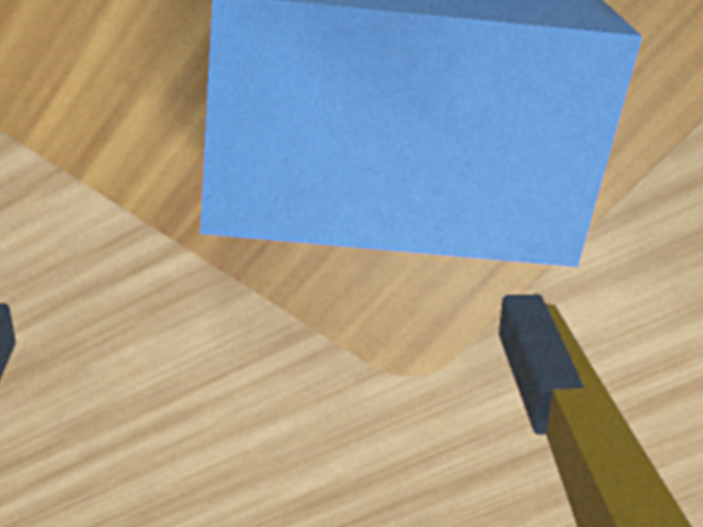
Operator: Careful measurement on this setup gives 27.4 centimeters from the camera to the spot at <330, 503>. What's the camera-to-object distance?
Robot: 27.4 centimeters
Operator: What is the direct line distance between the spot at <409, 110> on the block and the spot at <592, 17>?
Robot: 4 centimeters
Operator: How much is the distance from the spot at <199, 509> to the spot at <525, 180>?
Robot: 14.9 centimeters
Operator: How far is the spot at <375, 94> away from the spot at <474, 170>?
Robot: 2.6 centimeters
